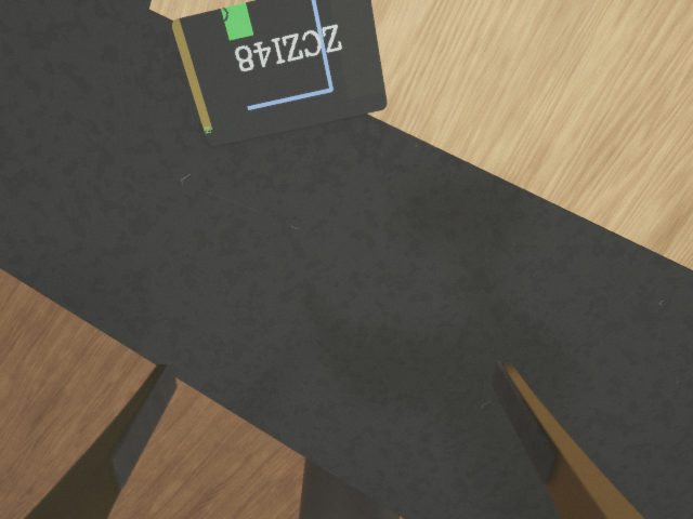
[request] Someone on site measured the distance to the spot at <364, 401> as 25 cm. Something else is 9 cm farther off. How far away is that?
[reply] 34 cm
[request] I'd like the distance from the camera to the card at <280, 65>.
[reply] 18.5 cm
